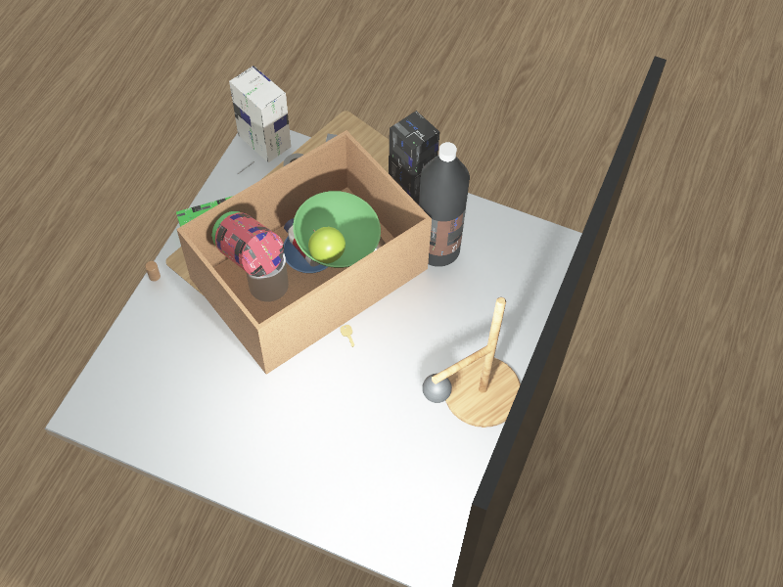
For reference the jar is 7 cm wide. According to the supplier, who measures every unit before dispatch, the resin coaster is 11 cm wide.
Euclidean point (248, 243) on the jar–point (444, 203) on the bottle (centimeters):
31
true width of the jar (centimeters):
7
